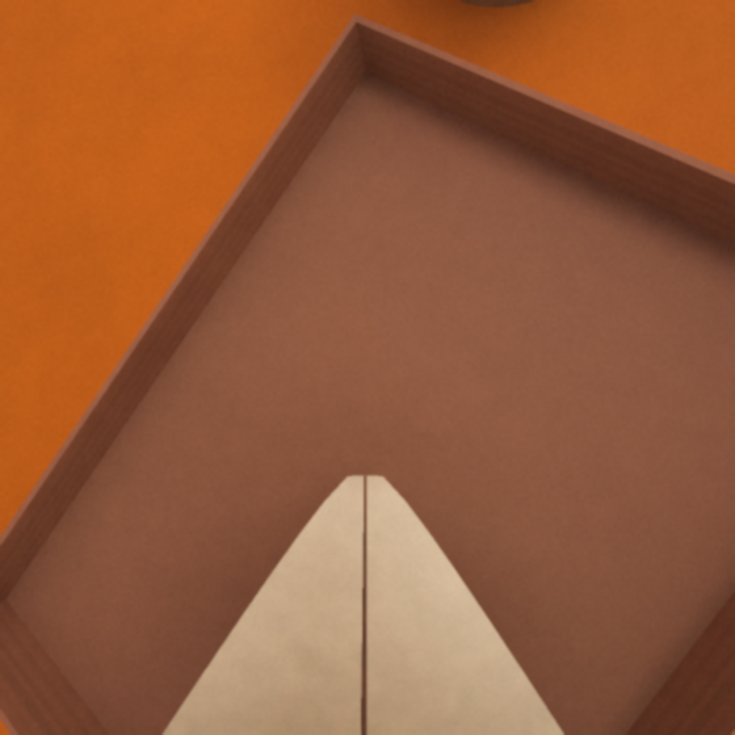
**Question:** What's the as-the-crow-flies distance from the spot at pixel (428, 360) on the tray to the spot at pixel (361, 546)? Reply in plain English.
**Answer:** Around 6 centimetres.

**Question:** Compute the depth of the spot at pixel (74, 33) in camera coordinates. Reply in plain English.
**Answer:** About 15.5 centimetres.

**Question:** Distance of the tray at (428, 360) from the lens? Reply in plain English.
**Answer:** About 10.4 centimetres from the camera.

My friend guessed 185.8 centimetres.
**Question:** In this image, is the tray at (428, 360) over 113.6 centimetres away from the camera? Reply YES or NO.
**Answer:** NO

